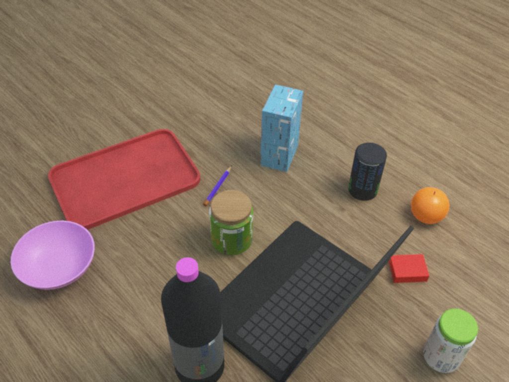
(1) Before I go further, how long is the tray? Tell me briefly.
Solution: I'd put the tray at 0.307 m.
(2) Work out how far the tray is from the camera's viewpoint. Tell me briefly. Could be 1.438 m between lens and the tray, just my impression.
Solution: I'd say 1.34 m.
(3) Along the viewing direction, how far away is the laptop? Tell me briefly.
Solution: 1.13 m from the camera.
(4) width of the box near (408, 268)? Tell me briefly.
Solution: roughly 0.072 m
